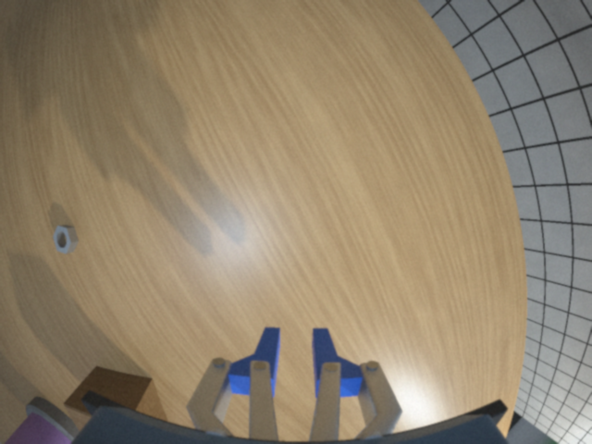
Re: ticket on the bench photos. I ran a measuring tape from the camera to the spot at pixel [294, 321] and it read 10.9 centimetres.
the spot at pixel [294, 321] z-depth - 10.9 centimetres
